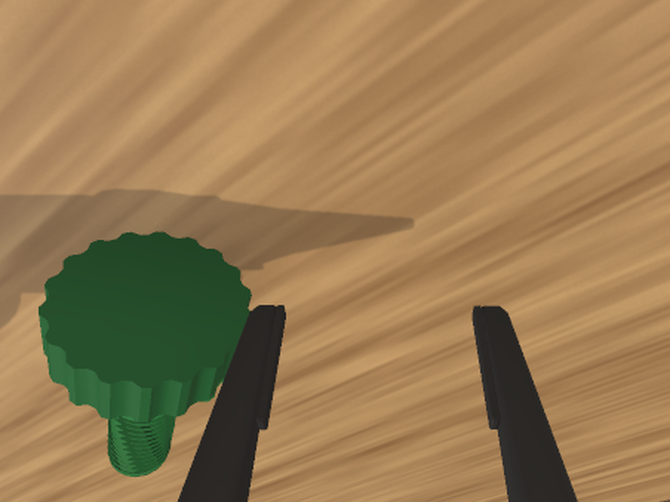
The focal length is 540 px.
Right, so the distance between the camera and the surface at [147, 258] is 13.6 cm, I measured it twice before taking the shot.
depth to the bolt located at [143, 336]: 12.1 cm.
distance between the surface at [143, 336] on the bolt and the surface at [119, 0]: 6.7 cm.
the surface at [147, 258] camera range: 13.6 cm.
